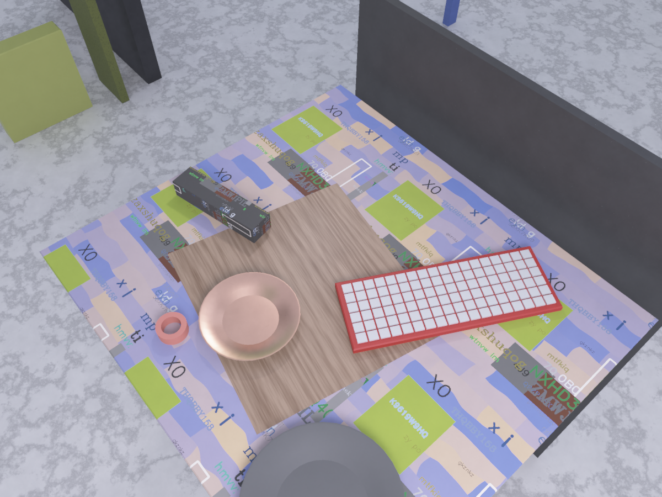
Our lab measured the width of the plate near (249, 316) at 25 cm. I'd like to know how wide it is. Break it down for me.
Physical size = 25.0 cm (from the question)
So the width is 25.0 cm.
